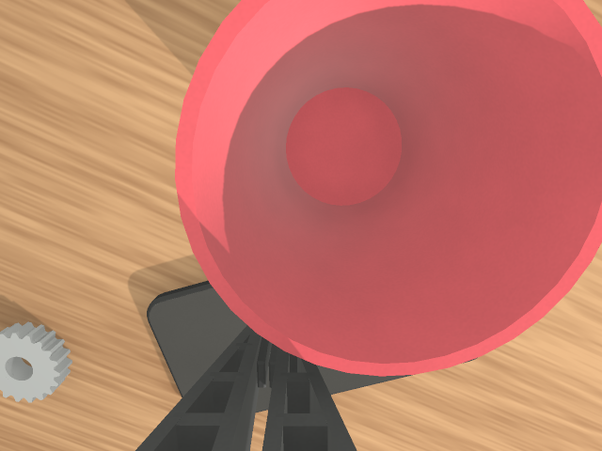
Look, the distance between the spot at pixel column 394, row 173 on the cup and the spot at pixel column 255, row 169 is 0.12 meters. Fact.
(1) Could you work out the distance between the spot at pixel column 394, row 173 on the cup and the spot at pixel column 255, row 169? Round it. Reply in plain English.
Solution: Straight-line distance, the spot at pixel column 394, row 173 on the cup to the spot at pixel column 255, row 169: 0.12 meters.
